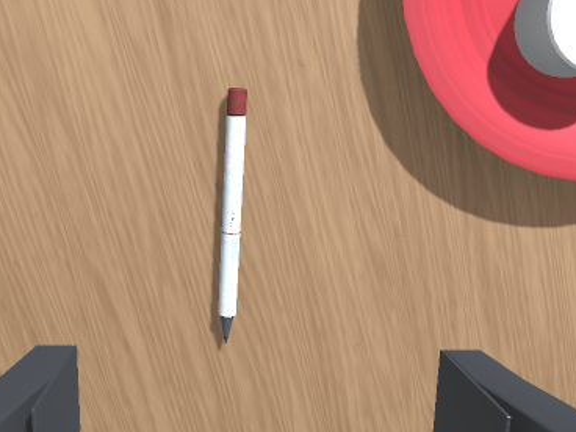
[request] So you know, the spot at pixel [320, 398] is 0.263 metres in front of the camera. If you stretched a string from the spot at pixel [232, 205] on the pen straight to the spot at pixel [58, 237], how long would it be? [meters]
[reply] 0.083 metres.
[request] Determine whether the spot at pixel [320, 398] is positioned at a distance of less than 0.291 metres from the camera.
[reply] Yes.
